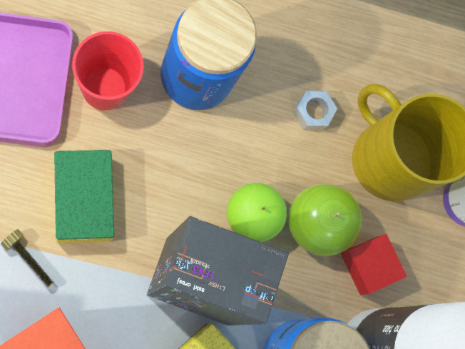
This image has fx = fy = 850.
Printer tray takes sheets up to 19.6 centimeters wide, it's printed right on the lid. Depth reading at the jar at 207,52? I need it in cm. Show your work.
True size: about 7.7 cm
Edges: (173, 29), (240, 74)
Size in pixels = sqrt((240 - 173)^2 + (74 - 29)^2) = 81 px
Distance = focal length * true size / size in pixels = 850 * 7.7 / 81 = 80.8 cm
